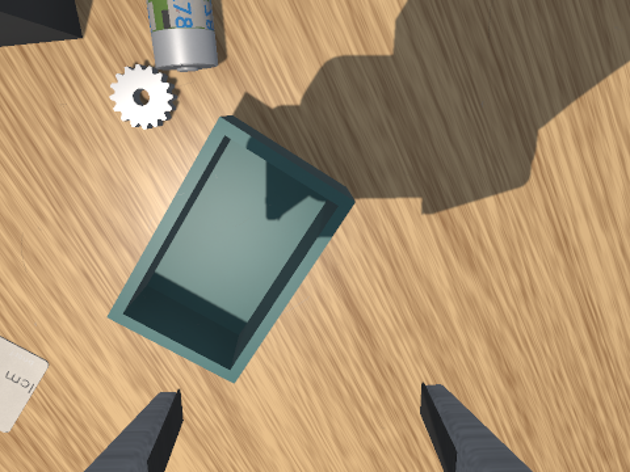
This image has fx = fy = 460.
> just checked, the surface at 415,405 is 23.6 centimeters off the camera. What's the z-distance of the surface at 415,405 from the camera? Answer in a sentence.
The surface at 415,405 is at a depth of 23.6 centimeters.
